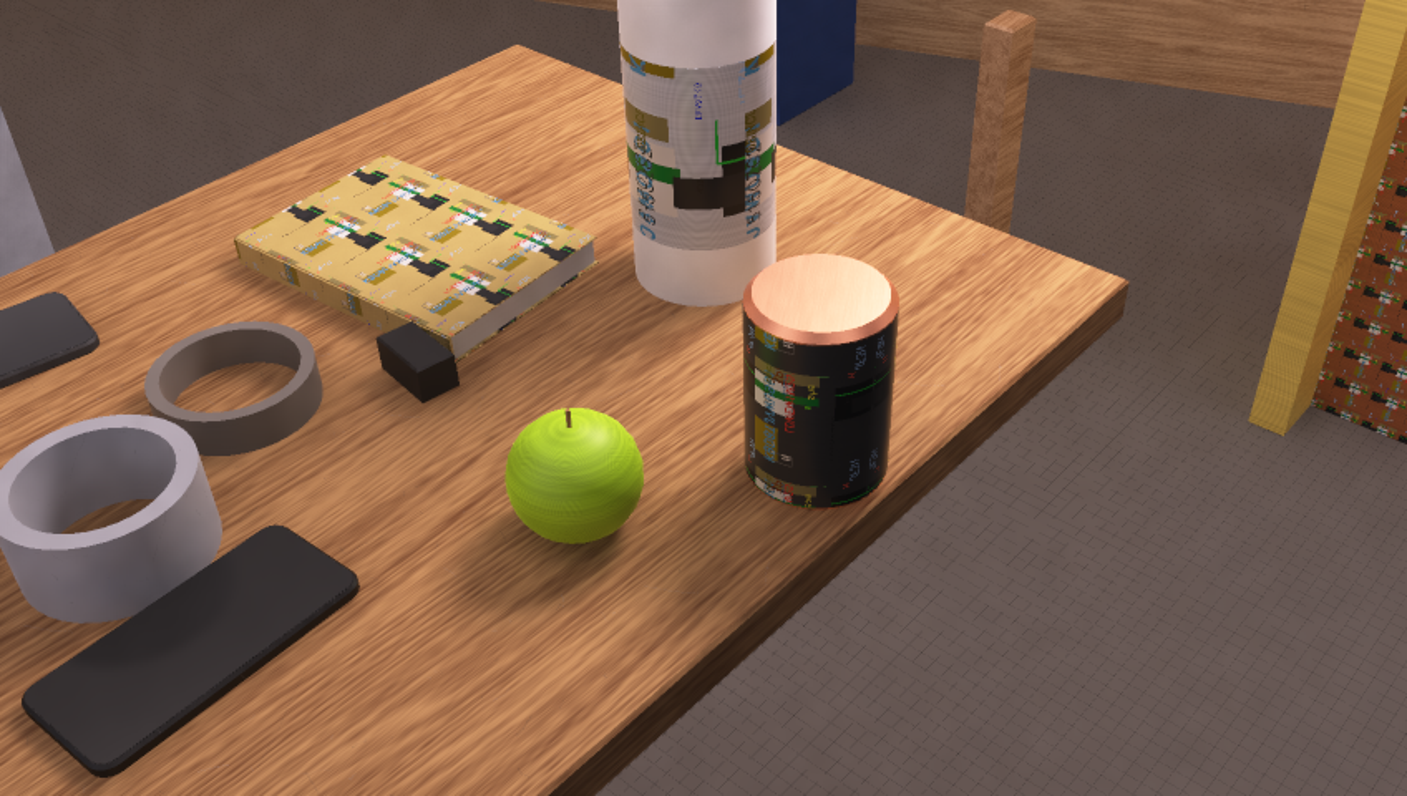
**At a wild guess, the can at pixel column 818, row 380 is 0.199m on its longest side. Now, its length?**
0.126m.

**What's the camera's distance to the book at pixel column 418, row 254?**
0.865m.

